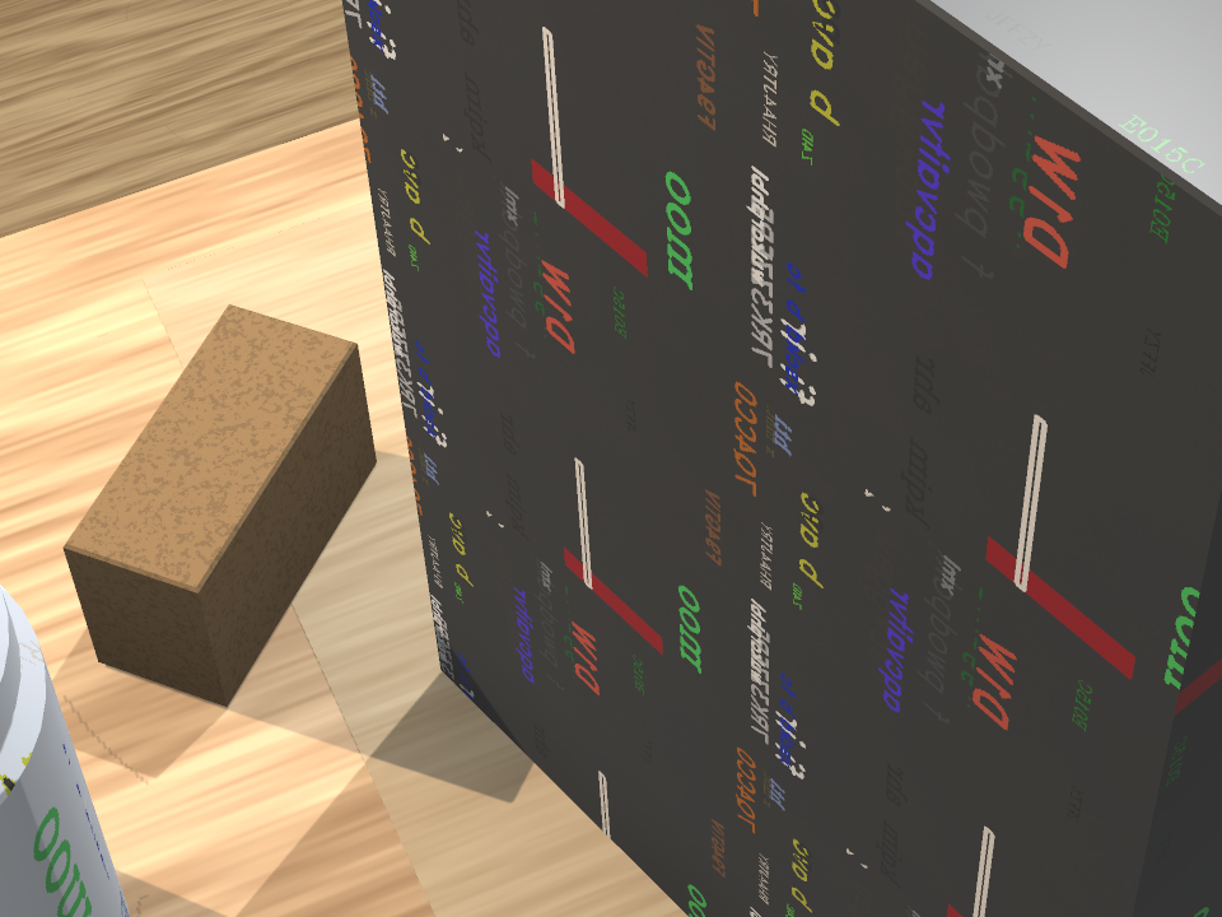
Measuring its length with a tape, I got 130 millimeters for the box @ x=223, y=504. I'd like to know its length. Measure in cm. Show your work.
True size: about 13.0 cm (as stated)
Answer: 13.0 cm
